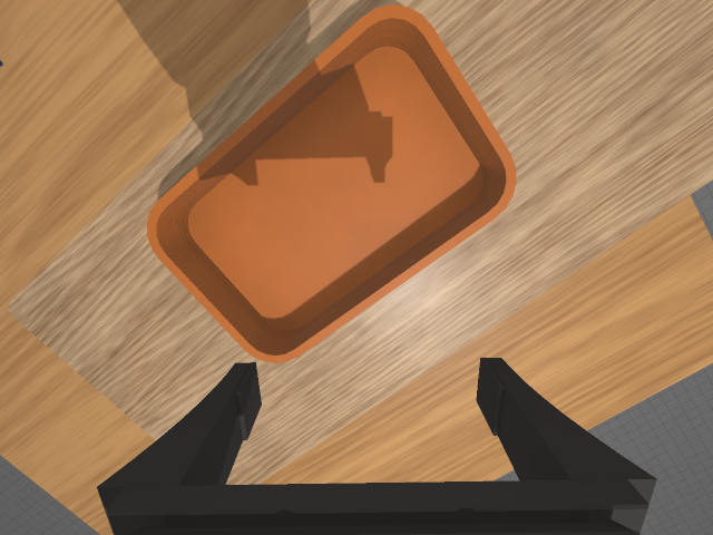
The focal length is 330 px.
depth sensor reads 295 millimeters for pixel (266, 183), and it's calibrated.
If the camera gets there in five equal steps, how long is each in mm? 59
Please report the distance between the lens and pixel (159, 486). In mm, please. 72
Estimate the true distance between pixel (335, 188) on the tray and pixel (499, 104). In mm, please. 156
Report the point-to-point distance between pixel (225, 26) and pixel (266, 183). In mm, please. 126
